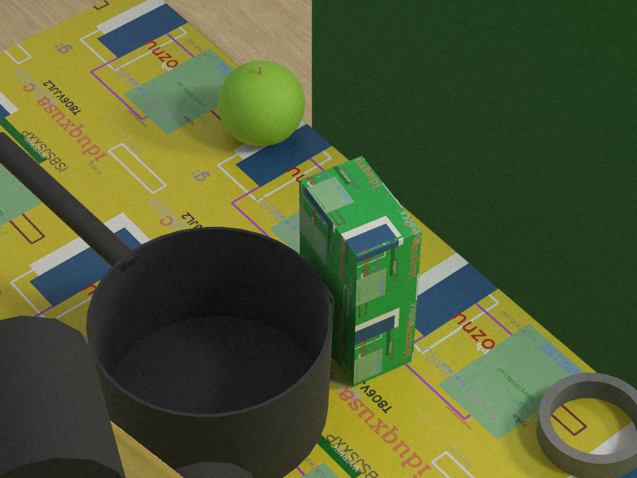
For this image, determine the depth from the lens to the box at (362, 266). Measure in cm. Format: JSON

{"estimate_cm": 141}

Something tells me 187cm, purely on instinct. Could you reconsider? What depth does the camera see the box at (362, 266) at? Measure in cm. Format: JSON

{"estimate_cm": 141}

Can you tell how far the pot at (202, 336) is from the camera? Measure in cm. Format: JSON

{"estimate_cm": 155.5}

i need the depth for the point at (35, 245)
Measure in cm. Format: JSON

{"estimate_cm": 163.3}

